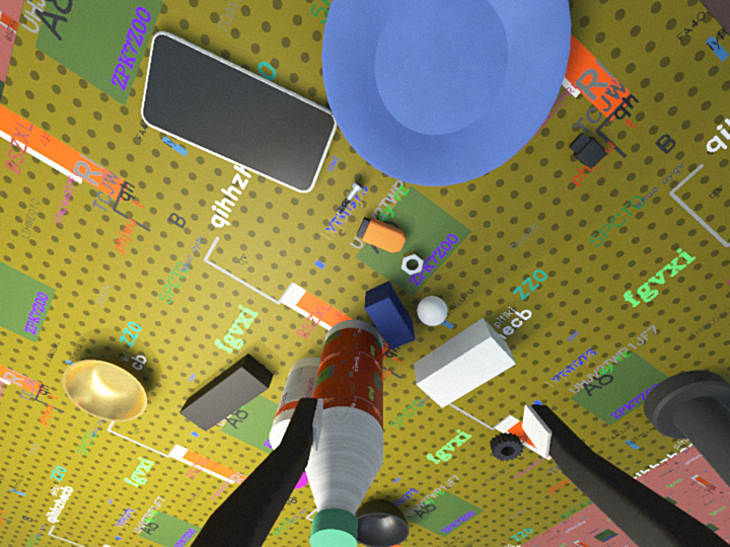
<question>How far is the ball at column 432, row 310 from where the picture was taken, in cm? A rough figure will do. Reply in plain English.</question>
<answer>In camera coordinates, the ball at column 432, row 310 has a depth of 37 centimeters.</answer>
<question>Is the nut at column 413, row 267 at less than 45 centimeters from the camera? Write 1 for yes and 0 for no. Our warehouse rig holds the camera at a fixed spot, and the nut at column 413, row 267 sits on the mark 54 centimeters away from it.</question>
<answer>0.</answer>
